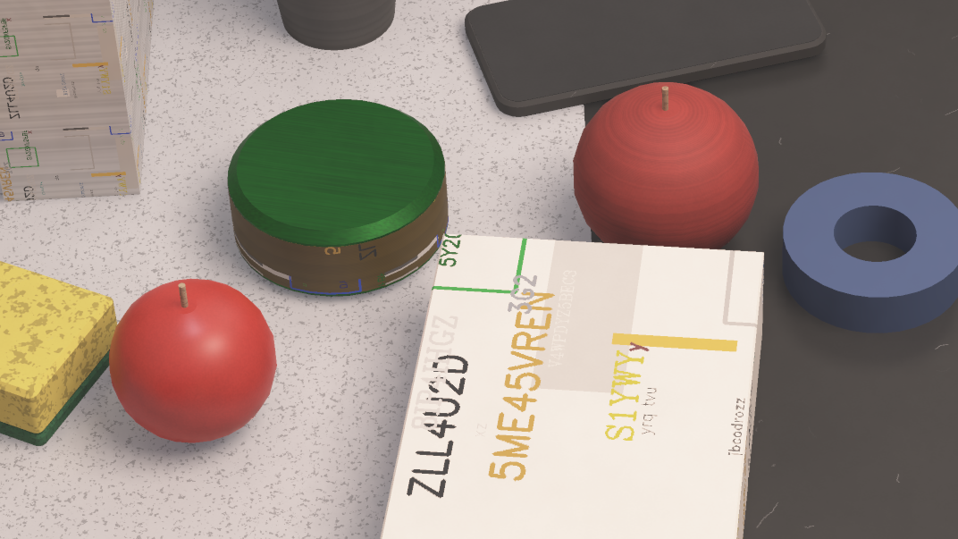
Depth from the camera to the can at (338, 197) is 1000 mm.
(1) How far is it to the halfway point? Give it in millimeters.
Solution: 500
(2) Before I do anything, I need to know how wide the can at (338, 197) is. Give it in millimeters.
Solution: 69
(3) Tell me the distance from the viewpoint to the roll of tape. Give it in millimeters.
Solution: 986
